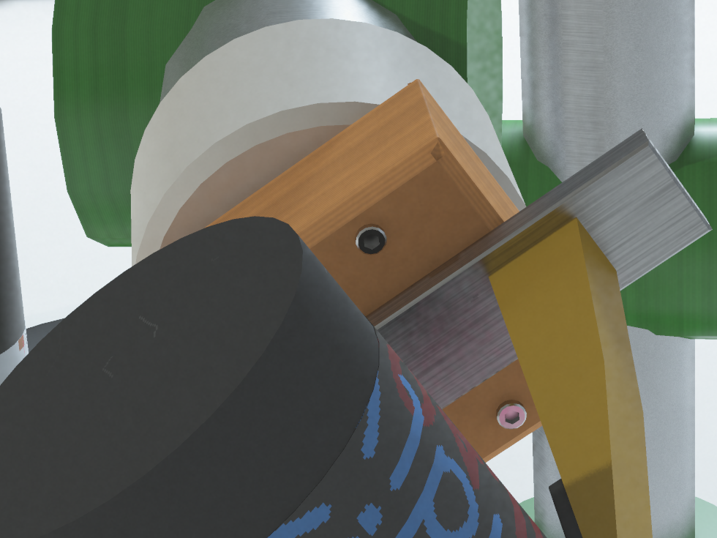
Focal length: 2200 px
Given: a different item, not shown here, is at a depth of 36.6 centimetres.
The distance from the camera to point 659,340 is 80.3 centimetres.
